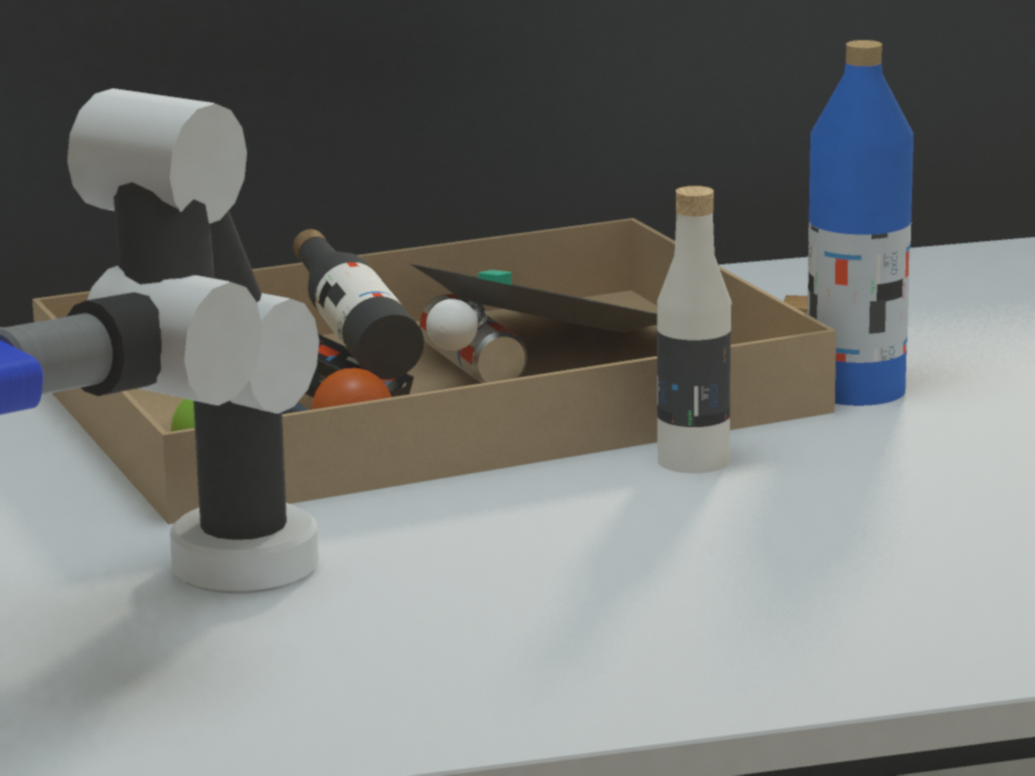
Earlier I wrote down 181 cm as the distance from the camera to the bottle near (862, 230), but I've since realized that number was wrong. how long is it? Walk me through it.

Depth: about 247.8 cm
Edges: (854, 405), (864, 41)
Apparent size = sqrt((864 - 854)^2 + (405 - 41)^2) = 364 px
Focal length: about 2890 px
True size = depth * apparent size / focal length = 247.8 * 364 / 2890 = 31.2 cm
